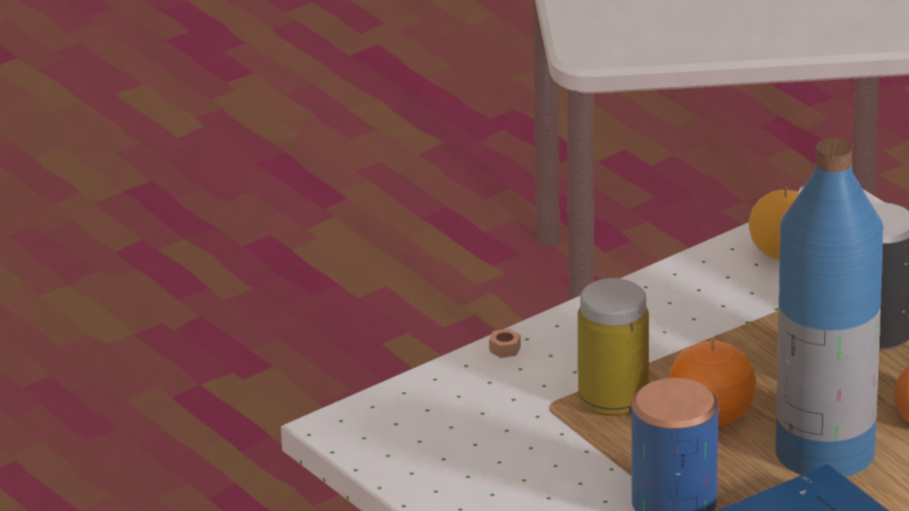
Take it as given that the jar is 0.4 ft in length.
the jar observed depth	13.6 ft
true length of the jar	0.4 ft
